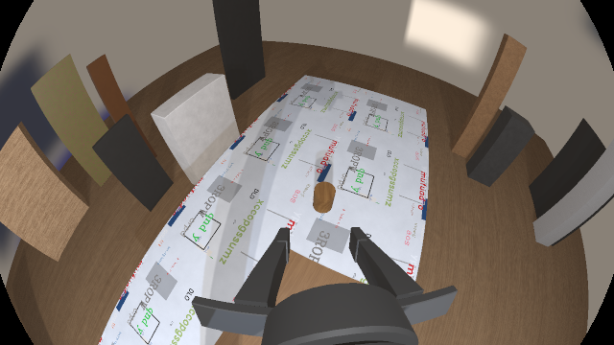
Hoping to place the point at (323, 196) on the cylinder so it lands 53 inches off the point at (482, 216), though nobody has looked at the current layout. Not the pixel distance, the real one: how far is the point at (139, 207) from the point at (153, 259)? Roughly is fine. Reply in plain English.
Straight-line distance, the point at (139, 207) to the point at (153, 259): 59 inches.
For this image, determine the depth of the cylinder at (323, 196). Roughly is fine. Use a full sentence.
The z-distance from the camera to the cylinder at (323, 196) is 17 inches.
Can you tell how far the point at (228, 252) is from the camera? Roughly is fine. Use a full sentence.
Relative to the camera, the point at (228, 252) sits at a depth of 16 inches.
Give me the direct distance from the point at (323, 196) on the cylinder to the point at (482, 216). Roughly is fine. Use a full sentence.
A string stretched from the point at (323, 196) on the cylinder to the point at (482, 216) would measure 74 inches.
